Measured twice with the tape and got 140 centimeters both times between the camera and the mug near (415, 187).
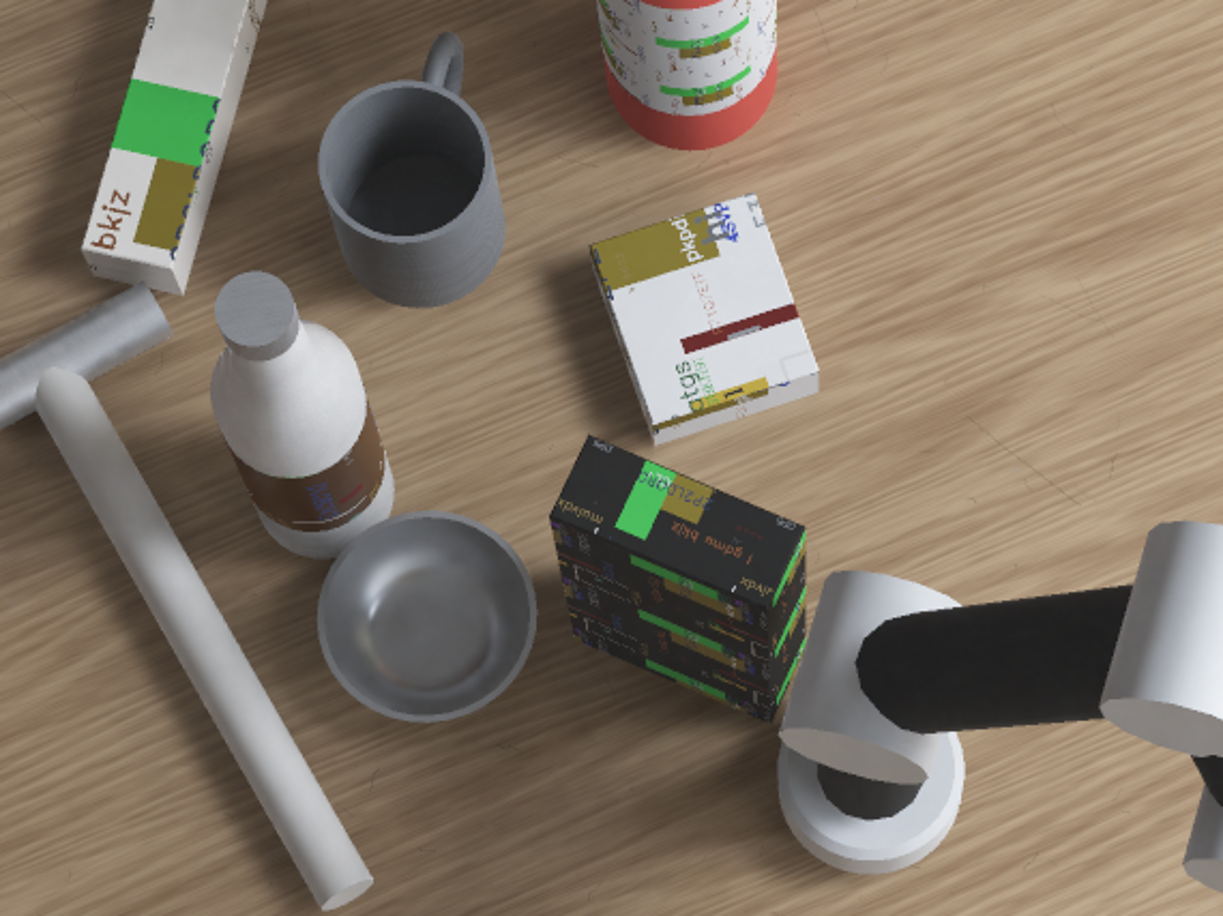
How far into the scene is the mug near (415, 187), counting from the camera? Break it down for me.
Distance from the camera = 140.0 cm (from the question)
There's nothing to calculate: the depth is 140.0 cm.
